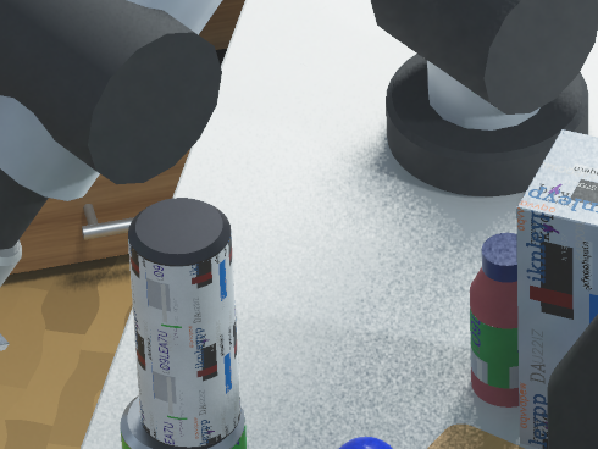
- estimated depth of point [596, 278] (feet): 11.3
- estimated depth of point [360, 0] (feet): 12.7
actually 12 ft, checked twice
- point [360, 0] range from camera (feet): 12
